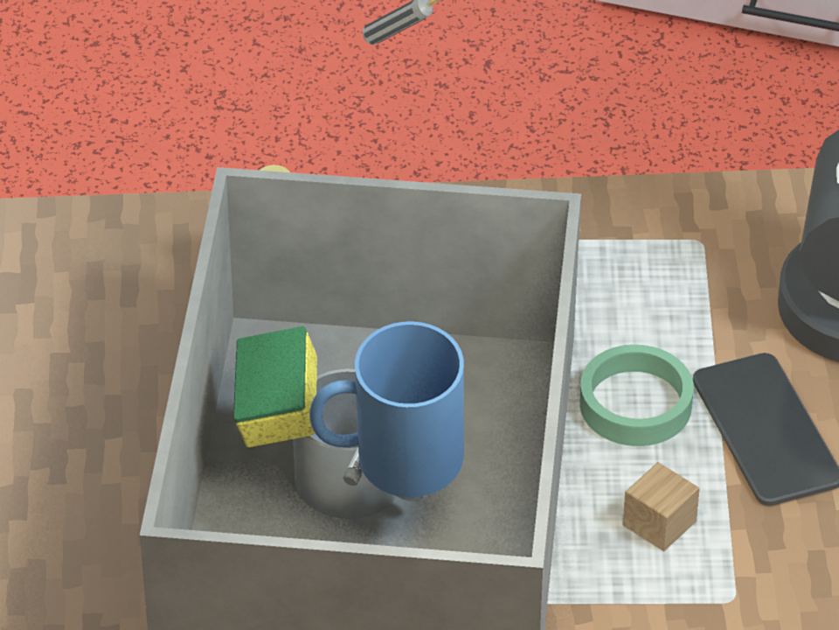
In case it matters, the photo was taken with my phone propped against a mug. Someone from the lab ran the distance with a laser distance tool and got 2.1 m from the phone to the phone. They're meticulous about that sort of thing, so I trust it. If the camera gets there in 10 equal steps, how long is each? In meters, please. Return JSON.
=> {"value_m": 0.21}
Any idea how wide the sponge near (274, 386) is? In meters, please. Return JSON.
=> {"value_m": 0.05}
